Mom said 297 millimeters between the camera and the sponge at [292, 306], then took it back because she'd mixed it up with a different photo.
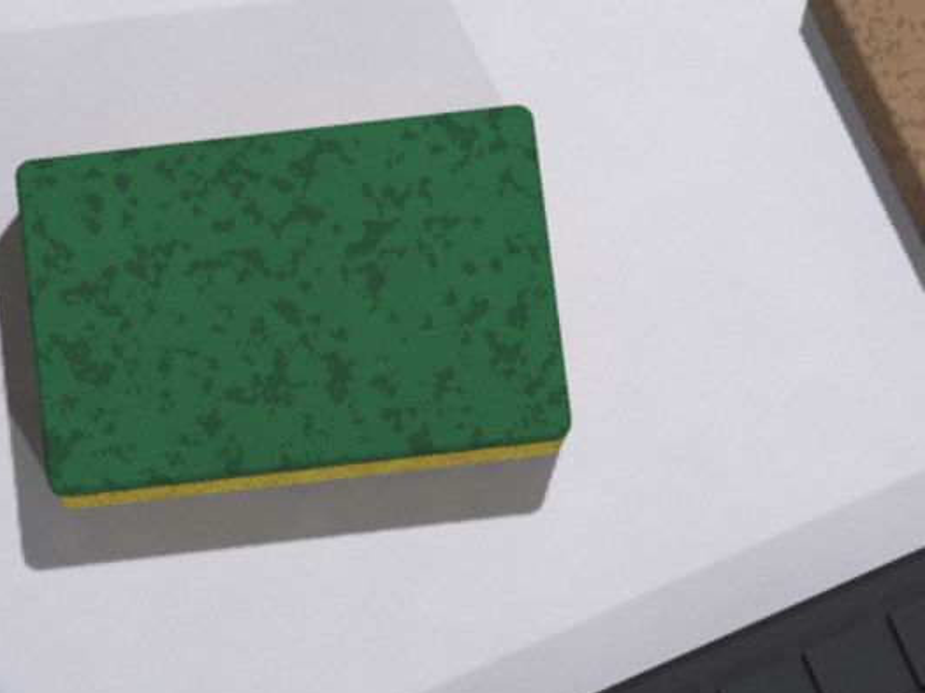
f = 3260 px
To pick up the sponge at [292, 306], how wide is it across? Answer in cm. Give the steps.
Distance ~ 66.2 cm
Edge pixels: (272, 133), (312, 481)
Span in the image = sqrt((312 - 272)**2 + (481 - 133)**2) = 350 px
Physical span = distance * span in the image / focal length = 66.2 * 350 / 3260 = 7.1 cm
